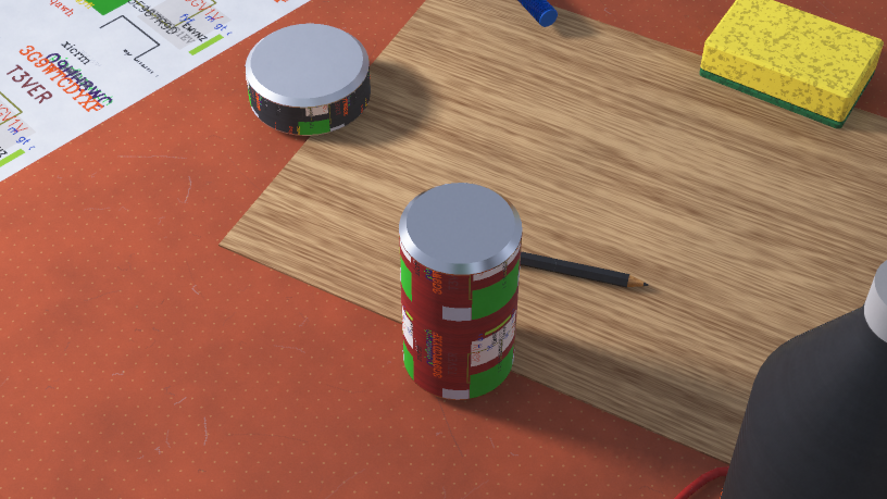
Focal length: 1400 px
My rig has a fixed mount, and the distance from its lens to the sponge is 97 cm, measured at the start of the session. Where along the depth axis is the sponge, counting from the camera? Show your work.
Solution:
Depth = 97.0 cm (as stated)
So the depth is 97.0 cm.
